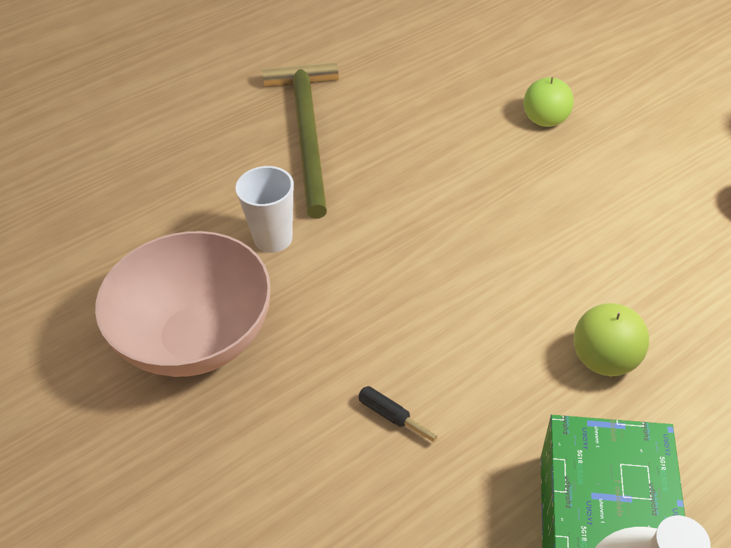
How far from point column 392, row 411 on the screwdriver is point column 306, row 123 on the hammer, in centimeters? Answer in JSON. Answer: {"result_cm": 46.9}
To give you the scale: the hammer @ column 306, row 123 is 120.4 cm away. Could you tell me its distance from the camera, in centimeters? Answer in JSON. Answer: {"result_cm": 120.4}
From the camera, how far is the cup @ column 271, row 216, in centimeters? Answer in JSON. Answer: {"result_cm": 102.5}
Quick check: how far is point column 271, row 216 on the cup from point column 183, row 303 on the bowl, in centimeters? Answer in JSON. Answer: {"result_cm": 14.5}
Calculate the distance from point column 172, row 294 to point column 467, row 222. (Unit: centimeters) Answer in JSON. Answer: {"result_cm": 37.6}
